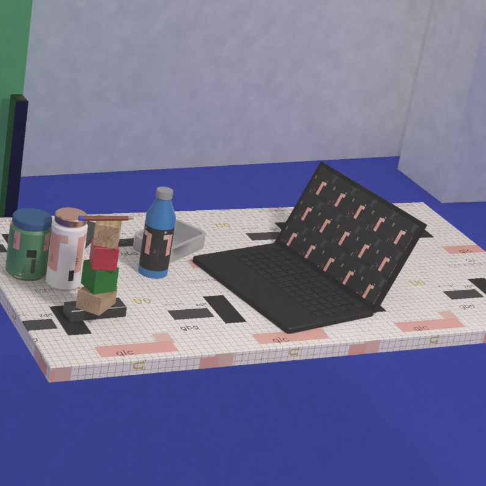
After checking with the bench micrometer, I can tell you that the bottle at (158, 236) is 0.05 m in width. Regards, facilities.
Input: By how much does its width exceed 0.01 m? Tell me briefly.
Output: That comes to 0.04 m.
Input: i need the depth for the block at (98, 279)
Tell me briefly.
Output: 2.2 m.
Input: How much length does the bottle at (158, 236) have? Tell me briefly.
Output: 0.16 m.
